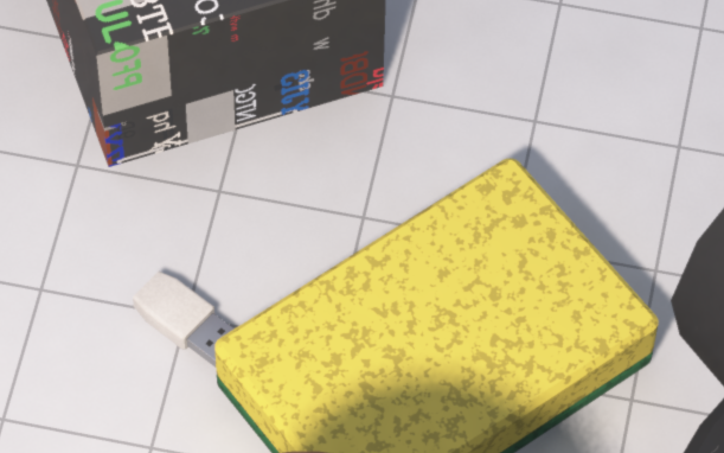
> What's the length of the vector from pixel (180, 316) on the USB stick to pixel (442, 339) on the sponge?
approx. 80 mm
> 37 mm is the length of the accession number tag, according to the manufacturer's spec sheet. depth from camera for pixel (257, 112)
approx. 1006 mm
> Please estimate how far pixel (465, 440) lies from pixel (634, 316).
approx. 65 mm
